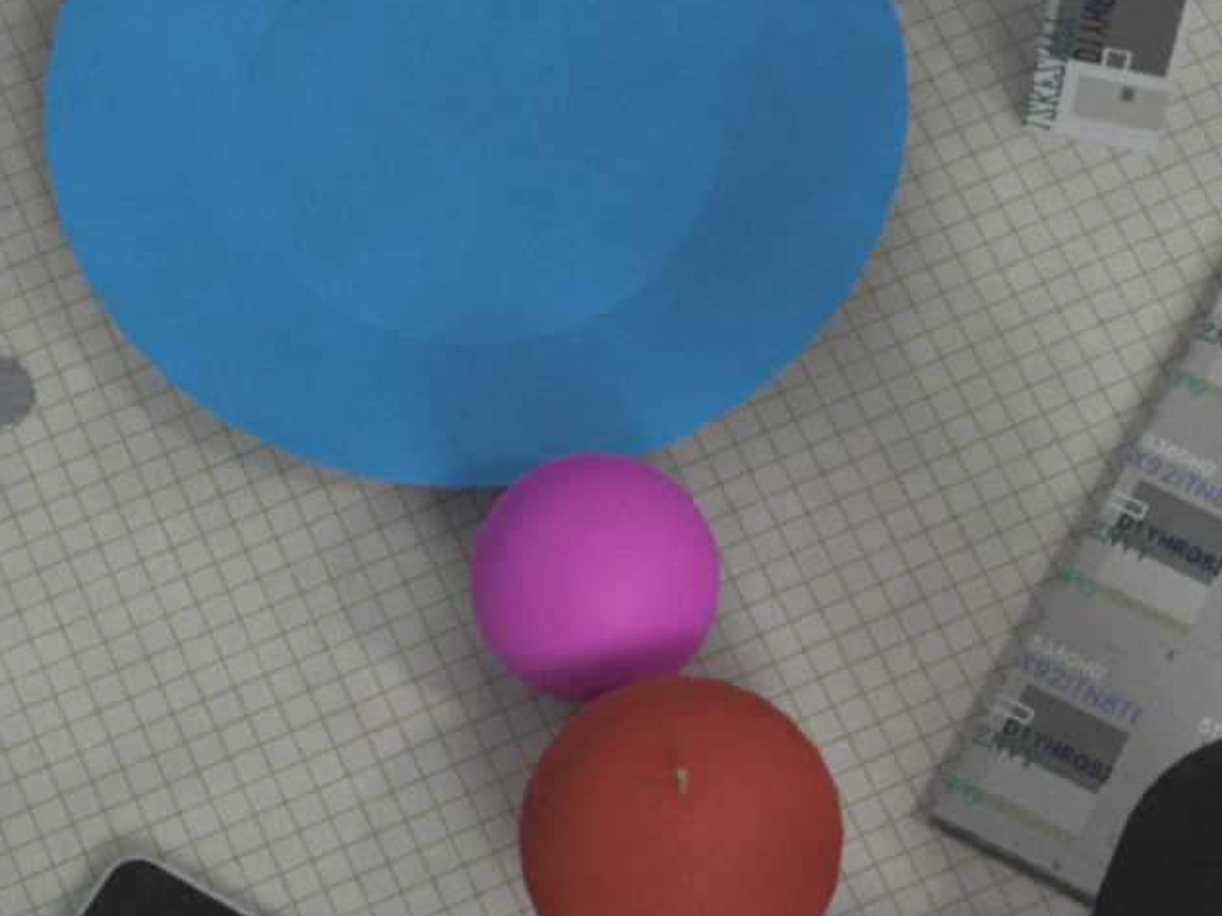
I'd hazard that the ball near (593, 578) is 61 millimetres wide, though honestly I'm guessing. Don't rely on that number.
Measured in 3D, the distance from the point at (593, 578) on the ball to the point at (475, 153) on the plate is 173 millimetres.
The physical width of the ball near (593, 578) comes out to 65 millimetres.
